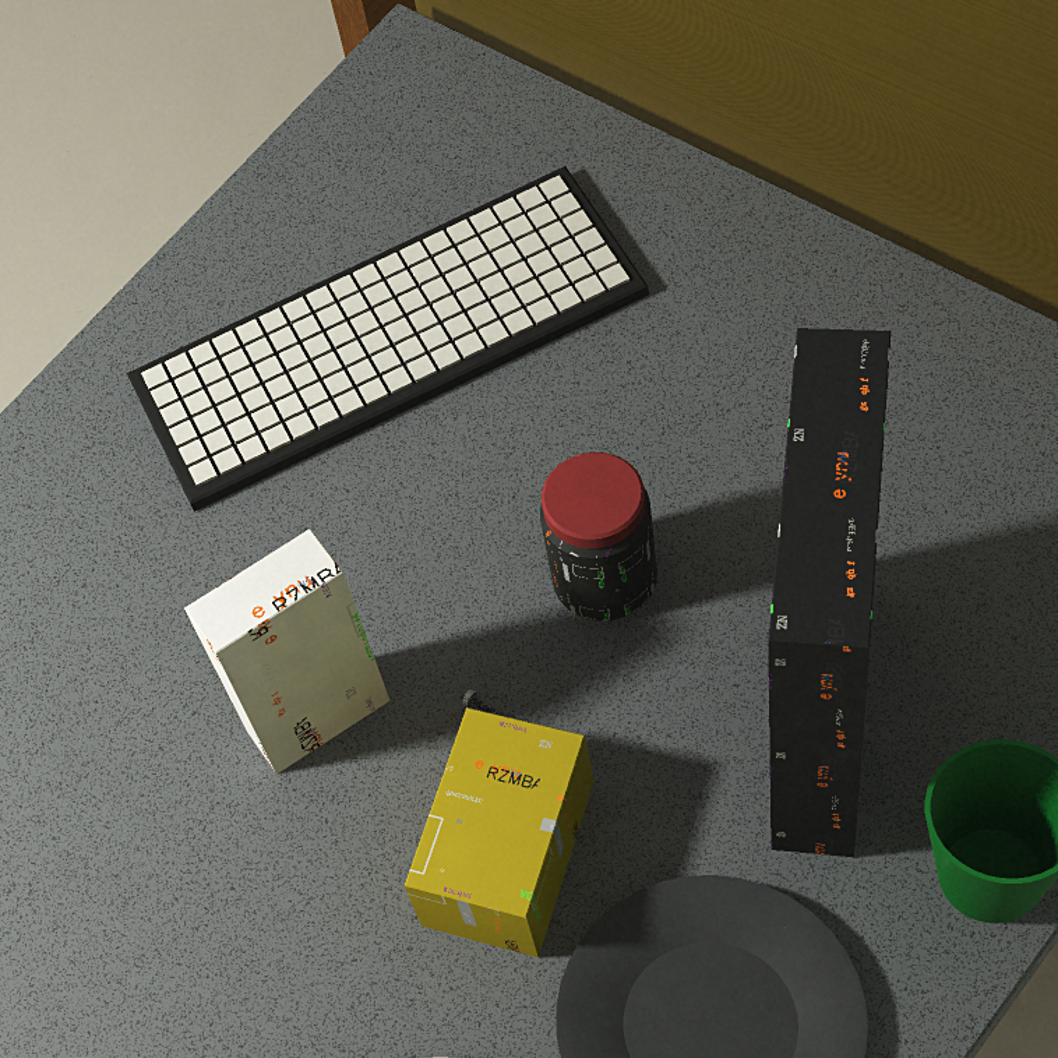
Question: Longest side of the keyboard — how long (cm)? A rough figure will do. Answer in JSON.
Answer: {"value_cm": 36}

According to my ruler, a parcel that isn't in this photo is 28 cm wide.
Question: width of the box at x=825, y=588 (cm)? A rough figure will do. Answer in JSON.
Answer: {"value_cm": 5}

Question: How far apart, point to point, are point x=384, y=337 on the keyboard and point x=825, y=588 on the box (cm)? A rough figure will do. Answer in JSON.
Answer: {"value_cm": 53}

